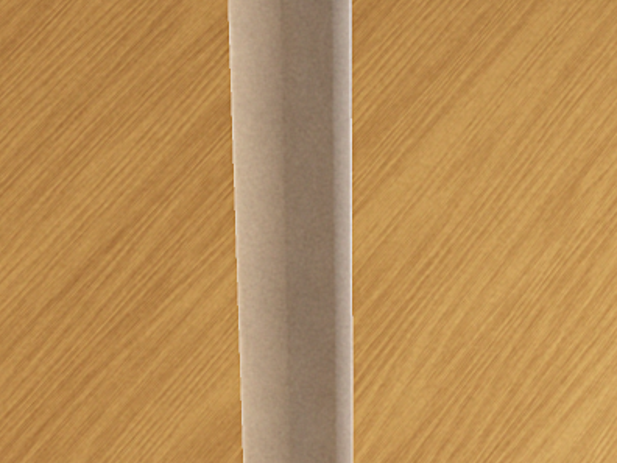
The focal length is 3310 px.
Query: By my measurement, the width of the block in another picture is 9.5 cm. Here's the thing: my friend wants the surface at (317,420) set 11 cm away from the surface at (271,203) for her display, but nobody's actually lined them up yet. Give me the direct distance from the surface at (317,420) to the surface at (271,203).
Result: 10.2 cm
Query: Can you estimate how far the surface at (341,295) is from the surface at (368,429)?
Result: 43.2 cm
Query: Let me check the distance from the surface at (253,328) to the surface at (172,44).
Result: 63 cm
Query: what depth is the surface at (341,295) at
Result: 117 cm
